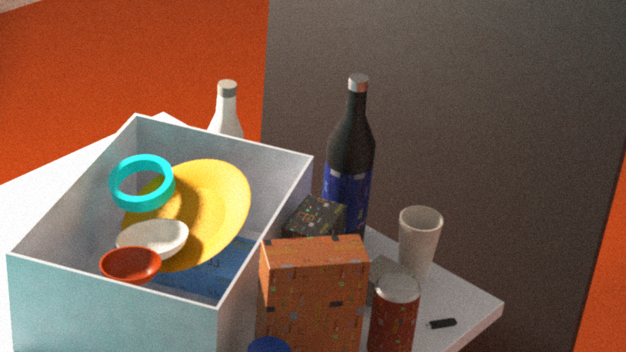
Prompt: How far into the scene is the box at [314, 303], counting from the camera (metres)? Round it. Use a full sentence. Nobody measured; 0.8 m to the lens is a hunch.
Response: The depth of the box at [314, 303] is 1.6 m.

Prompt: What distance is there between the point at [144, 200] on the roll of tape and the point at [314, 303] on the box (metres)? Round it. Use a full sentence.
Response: As the crow flies, the point at [144, 200] on the roll of tape to the point at [314, 303] on the box is 0.3 m.

